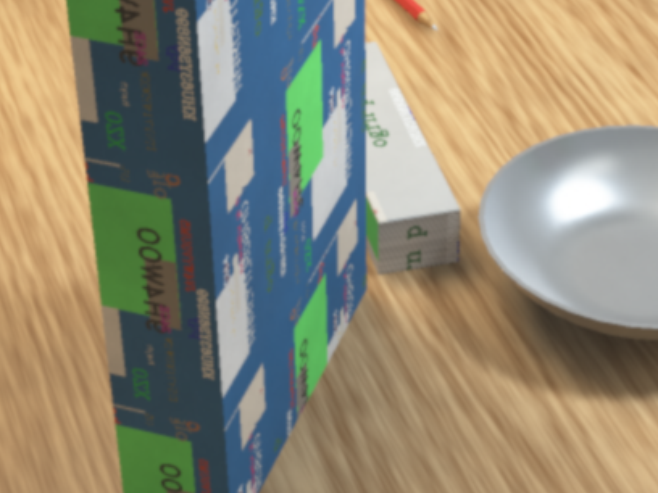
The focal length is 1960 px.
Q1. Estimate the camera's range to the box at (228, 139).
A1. 0.81 metres.

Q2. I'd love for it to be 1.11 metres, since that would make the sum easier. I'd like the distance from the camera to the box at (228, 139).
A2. 0.81 metres.

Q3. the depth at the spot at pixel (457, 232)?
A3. 1.09 metres.

